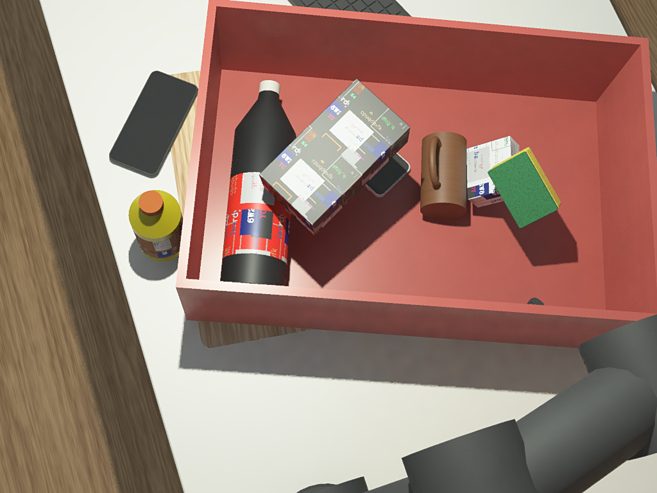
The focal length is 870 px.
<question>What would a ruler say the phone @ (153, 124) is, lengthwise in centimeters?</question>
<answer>15.7 centimetres</answer>
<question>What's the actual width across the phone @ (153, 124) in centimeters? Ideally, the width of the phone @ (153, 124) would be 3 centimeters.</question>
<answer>7.8 centimetres</answer>
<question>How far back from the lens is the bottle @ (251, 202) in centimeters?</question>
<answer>115.9 centimetres</answer>
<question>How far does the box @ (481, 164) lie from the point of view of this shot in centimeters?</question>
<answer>123.6 centimetres</answer>
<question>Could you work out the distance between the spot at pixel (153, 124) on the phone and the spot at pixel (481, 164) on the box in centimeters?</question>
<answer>47.8 centimetres</answer>
